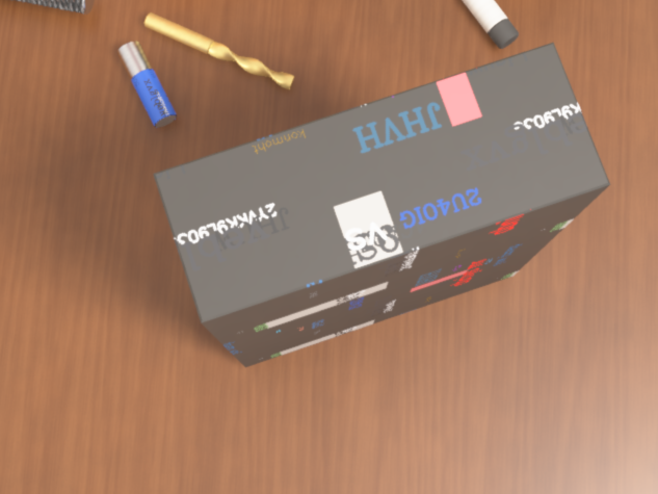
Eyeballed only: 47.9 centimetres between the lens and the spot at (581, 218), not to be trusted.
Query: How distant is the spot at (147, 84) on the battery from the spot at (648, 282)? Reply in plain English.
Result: Straight line: 30.5 centimetres.
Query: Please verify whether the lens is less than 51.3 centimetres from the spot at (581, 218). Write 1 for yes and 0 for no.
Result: 0
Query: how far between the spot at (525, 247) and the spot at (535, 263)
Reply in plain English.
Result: That's roughly 11.9 centimetres.
